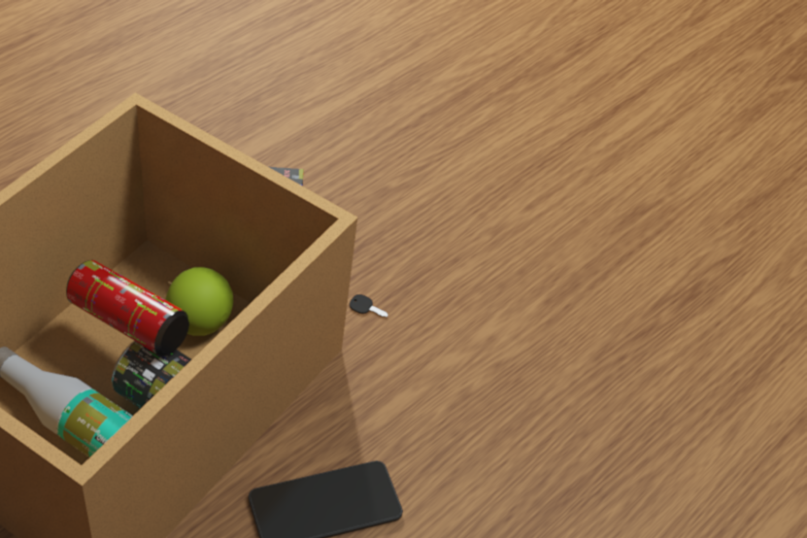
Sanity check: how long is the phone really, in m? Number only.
0.15
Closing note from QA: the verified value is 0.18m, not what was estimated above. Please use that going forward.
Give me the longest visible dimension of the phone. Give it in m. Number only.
0.18
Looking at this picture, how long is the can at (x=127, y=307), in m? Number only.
0.17
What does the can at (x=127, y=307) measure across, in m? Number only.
0.06
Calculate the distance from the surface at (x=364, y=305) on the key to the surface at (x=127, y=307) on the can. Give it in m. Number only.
0.37
